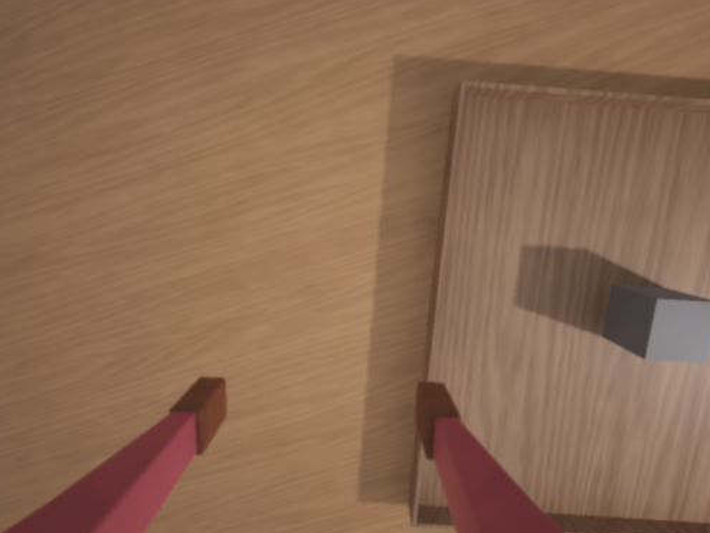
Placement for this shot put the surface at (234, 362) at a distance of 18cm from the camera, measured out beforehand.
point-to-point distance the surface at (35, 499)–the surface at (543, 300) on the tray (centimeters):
28.4
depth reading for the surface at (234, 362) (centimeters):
18
